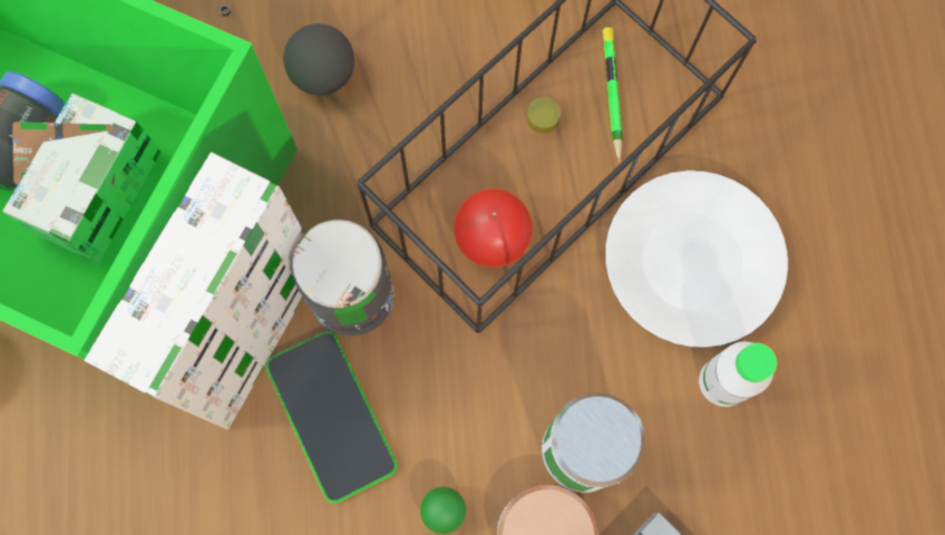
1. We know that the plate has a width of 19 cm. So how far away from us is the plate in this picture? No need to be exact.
Approx. 111 cm.
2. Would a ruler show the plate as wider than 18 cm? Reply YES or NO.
YES.
